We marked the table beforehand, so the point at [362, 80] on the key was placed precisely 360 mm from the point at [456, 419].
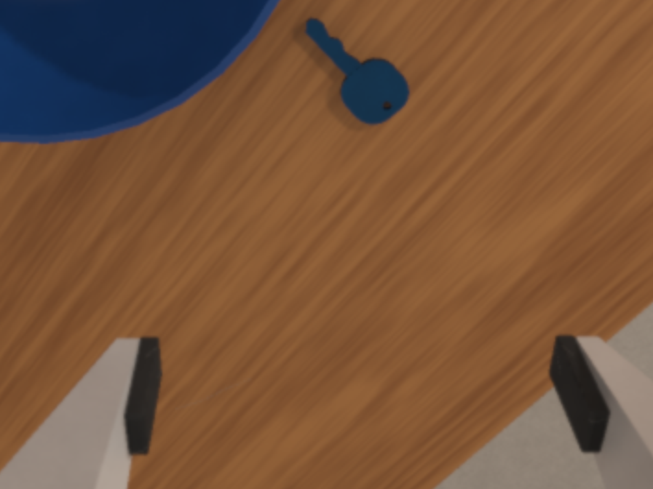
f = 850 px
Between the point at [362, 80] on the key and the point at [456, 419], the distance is 360 mm.
